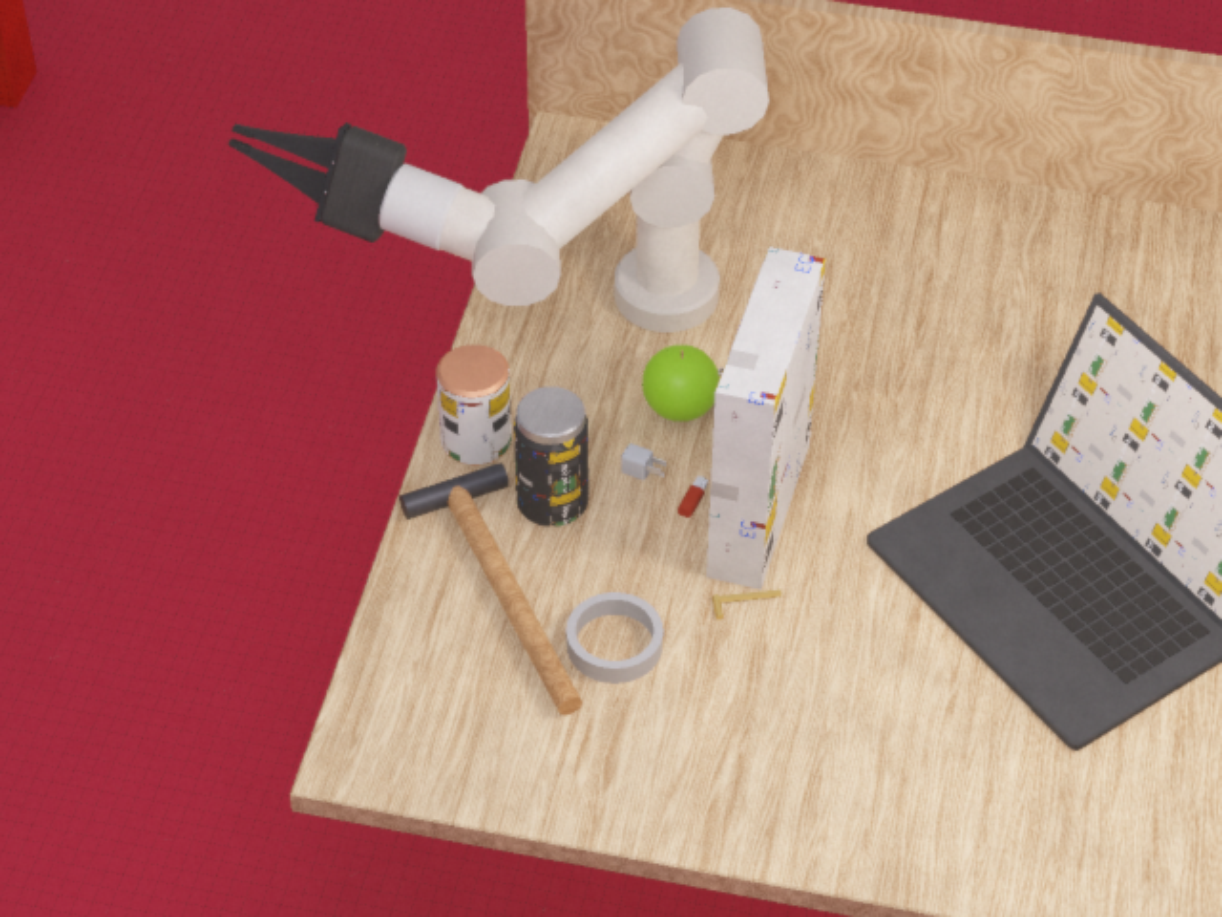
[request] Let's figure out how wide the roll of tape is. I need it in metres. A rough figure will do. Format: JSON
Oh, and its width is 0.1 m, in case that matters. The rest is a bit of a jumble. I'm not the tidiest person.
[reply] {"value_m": 0.1}
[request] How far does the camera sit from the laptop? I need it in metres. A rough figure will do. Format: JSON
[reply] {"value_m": 3}
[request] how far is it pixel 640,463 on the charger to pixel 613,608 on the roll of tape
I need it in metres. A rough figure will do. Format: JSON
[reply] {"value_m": 0.2}
